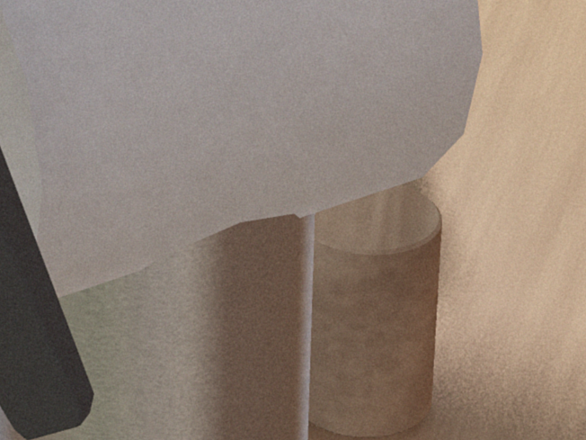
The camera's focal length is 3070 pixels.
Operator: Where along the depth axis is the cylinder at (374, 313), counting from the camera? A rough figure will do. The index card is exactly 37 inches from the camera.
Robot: approximately 23 inches
